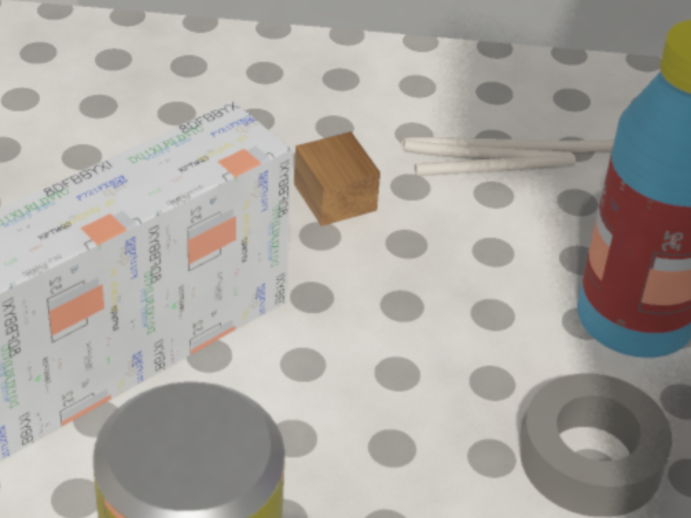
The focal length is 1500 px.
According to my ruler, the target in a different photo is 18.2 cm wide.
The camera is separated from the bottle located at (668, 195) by 56.8 cm.
